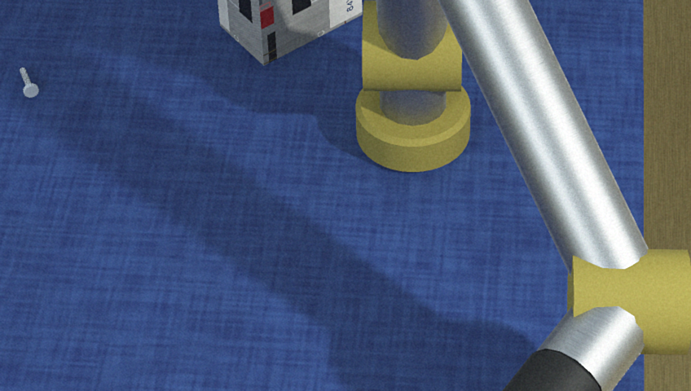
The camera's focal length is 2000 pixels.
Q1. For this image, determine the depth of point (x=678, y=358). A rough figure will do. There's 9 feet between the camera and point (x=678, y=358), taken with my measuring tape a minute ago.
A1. 9 feet.

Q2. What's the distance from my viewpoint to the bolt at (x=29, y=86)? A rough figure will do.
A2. 6 feet.

